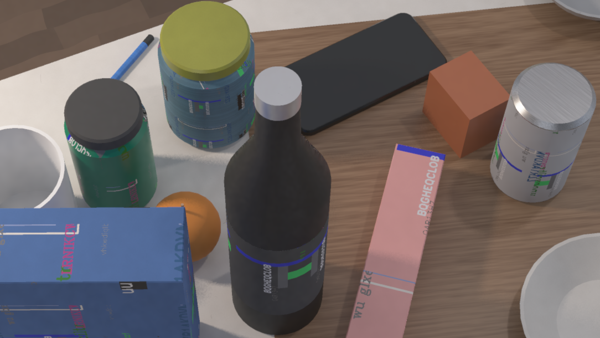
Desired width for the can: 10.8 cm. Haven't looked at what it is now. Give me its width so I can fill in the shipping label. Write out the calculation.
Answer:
Distance from the camera ≈ 98.0 cm
Edges: (502, 119), (579, 145)
Size in the image = √((579 - 502)² + (145 - 119)²) = 81 px
Focal length ≈ 1210 px
Physical size = distance from the camera · size in the image / focal length = 98.0 · 81 / 1210 = 6.6 cm
